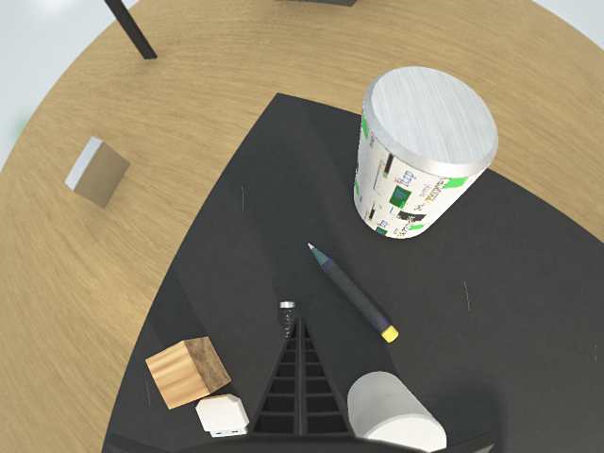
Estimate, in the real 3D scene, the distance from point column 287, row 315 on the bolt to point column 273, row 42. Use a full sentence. Taking depth into account, point column 287, row 315 on the bolt and point column 273, row 42 are 1764 millimeters apart.
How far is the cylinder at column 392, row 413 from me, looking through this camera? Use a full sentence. The range from the camera to the cylinder at column 392, row 413 is 92 millimeters.
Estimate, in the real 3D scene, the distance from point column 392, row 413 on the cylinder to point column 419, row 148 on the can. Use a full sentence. Measured point to point, point column 392, row 413 on the cylinder and point column 419, row 148 on the can are 119 millimeters apart.
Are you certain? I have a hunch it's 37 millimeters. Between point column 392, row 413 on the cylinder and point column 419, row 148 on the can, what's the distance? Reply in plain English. Straight-line distance, point column 392, row 413 on the cylinder to point column 419, row 148 on the can: 119 millimeters.
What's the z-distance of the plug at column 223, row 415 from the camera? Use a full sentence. Relative to the camera, the plug at column 223, row 415 sits at a depth of 161 millimeters.
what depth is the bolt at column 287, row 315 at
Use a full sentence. The bolt at column 287, row 315 has a depth from the camera of 186 millimeters.
